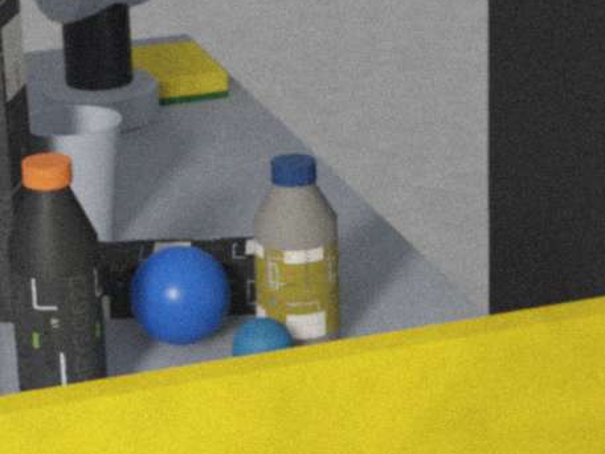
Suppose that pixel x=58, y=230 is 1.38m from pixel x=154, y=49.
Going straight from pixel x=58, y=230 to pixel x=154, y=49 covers 1.38m.
